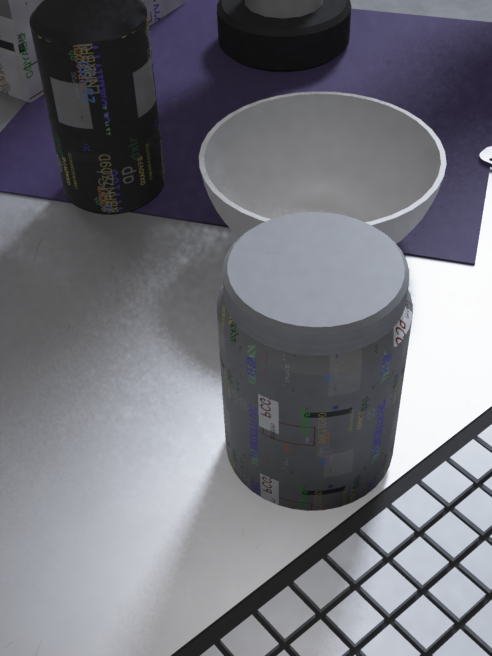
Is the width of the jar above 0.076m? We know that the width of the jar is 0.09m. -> Yes
